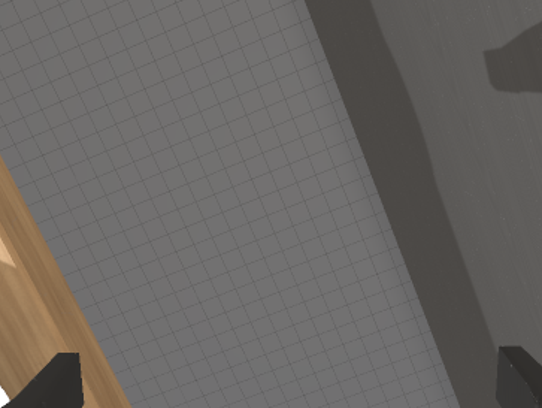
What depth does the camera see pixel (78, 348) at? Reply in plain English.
25.8cm from the camera.

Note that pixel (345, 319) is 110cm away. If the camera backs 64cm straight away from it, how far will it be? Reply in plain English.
That comes to 174cm.

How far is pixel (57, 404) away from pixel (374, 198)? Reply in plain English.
94.7cm

